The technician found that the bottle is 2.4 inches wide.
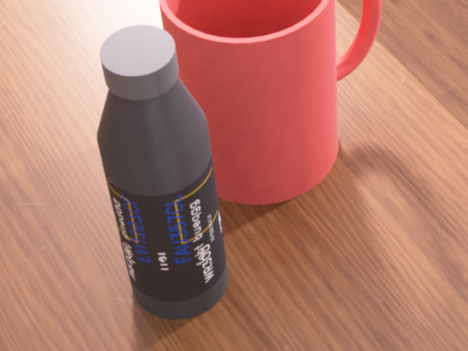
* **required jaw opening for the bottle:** 2.4 inches.
